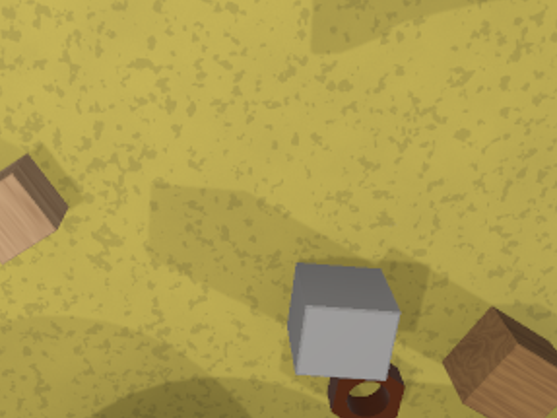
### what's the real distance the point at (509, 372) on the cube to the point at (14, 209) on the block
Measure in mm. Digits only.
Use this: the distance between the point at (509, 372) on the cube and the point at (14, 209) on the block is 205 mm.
205

